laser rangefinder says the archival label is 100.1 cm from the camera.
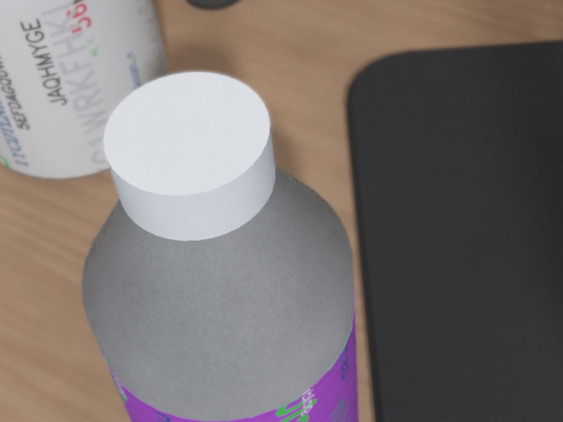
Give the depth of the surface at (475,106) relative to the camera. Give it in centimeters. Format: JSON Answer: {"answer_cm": 35.4}
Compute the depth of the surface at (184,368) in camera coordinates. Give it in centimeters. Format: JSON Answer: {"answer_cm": 19.2}
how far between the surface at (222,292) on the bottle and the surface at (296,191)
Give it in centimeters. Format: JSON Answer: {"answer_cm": 2.8}
